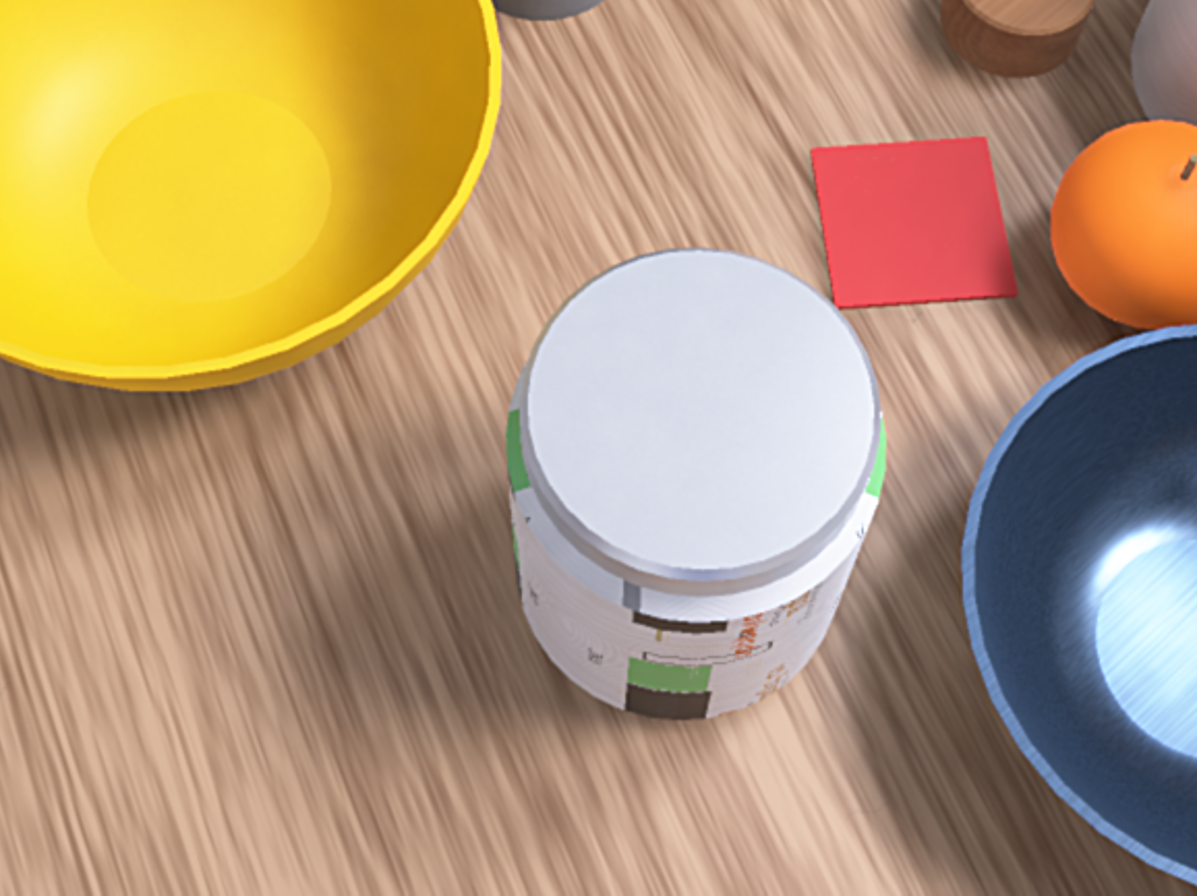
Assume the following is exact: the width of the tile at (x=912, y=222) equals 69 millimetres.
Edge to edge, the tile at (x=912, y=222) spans 69 millimetres.
